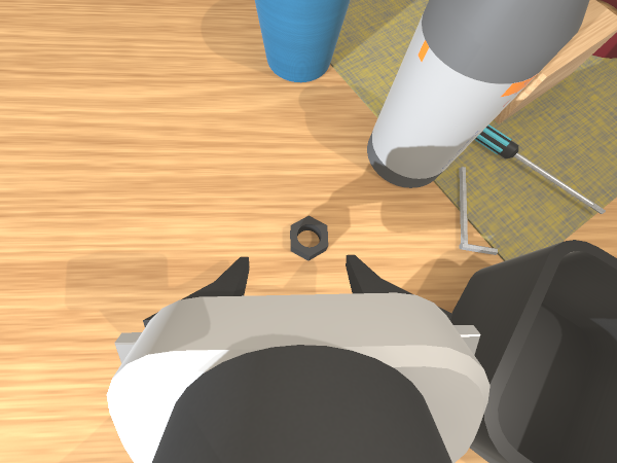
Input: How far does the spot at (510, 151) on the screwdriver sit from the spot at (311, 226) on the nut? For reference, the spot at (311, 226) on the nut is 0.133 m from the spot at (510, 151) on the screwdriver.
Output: 0.133 m.
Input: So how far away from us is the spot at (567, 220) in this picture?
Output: 0.186 m.
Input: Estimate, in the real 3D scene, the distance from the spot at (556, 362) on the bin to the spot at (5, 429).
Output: 0.265 m.
